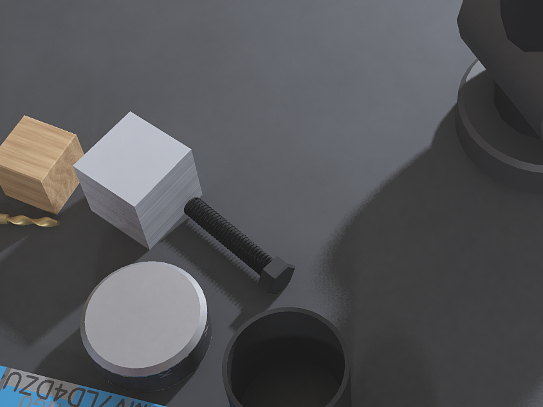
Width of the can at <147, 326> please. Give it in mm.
83 millimeters
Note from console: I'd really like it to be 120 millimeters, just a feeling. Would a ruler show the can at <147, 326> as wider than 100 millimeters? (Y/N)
N
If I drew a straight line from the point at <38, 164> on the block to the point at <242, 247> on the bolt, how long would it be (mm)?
160 millimeters
